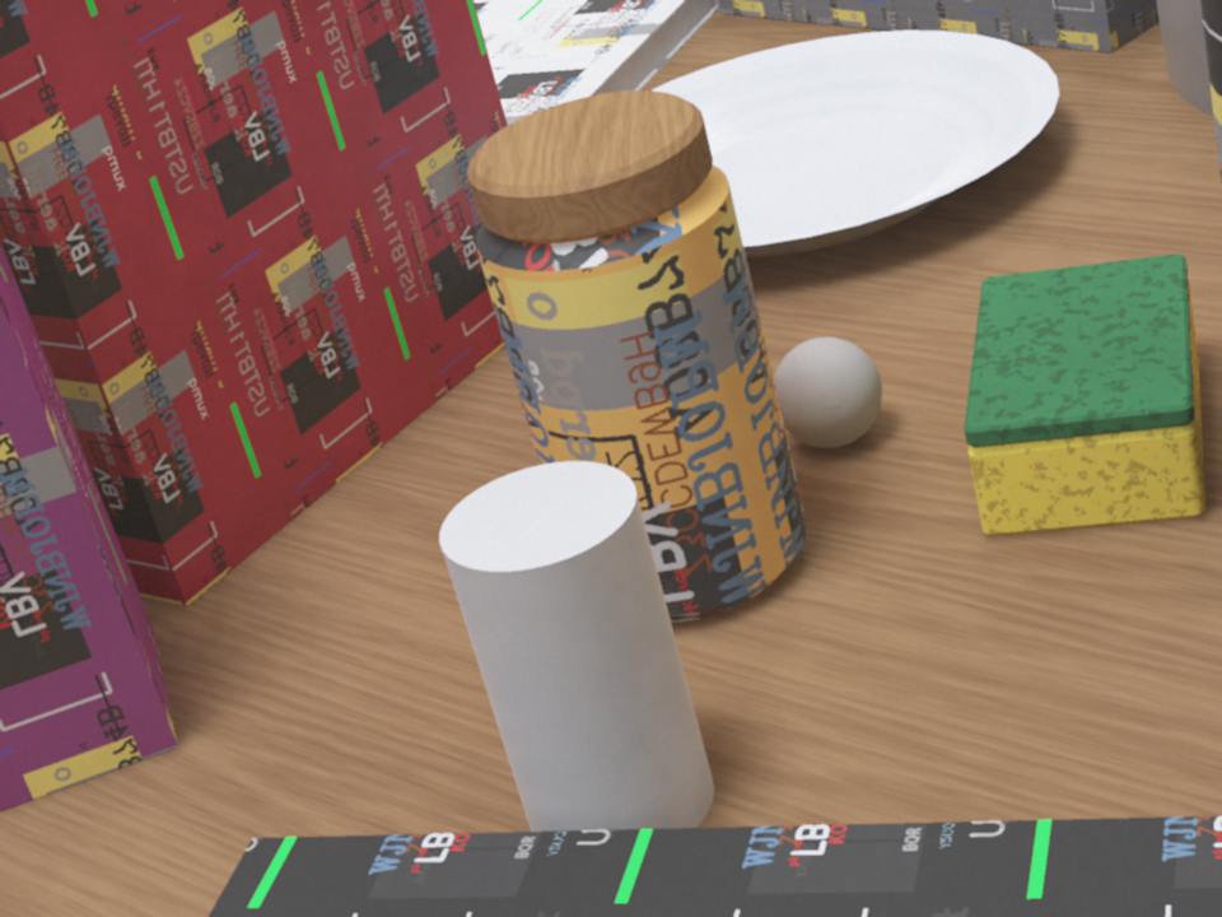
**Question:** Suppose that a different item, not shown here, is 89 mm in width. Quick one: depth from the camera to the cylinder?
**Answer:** 484 mm

